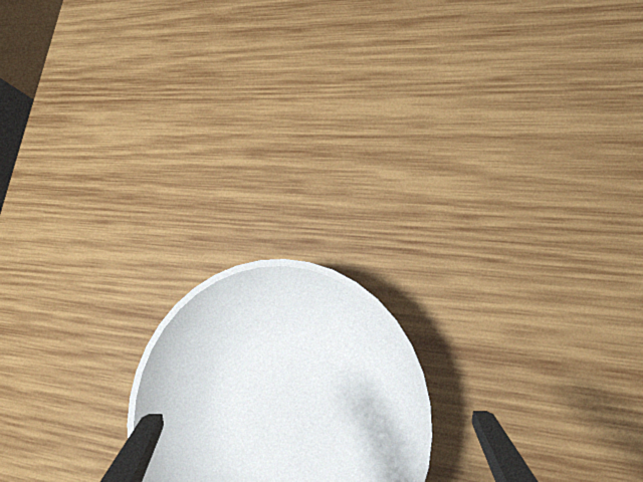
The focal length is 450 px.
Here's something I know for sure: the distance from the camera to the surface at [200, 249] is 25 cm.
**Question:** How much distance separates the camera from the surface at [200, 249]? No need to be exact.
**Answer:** 25 cm

